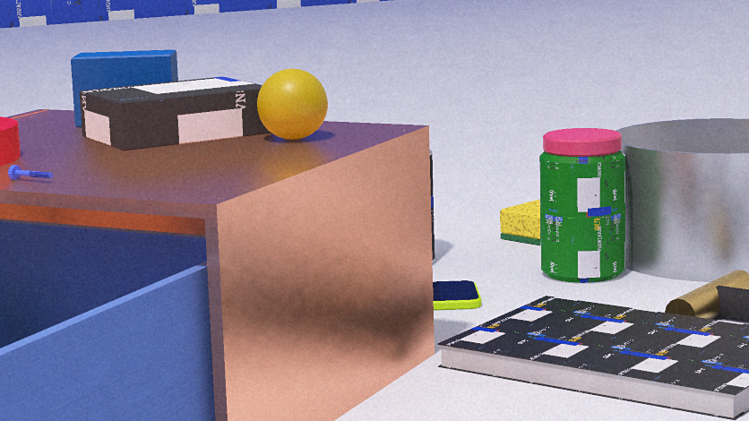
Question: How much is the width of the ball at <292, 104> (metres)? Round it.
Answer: 0.05

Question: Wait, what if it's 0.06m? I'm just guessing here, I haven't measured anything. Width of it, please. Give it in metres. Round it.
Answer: 0.05

